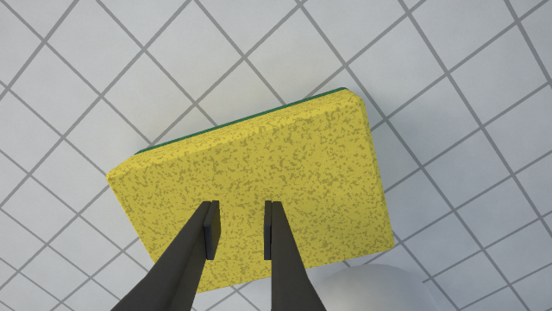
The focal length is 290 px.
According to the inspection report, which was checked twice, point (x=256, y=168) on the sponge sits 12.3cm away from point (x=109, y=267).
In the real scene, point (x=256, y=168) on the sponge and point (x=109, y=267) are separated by 12.3cm, point to point.
